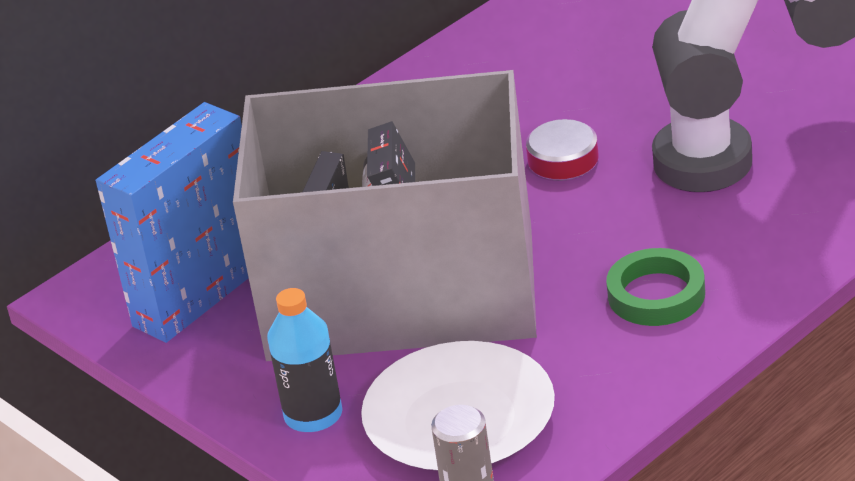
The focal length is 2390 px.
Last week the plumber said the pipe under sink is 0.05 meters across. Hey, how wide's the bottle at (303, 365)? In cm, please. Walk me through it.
Distance from the camera ≈ 249.4 cm
Opposite edges: (273, 365), (332, 354)
Size in pixels = √((332 − 273)² + (365 − 354)²) = 60 px
Real size = distance from the camera × size in pixels / focal length = 249.4 × 60 / 2390 = 6.3 cm
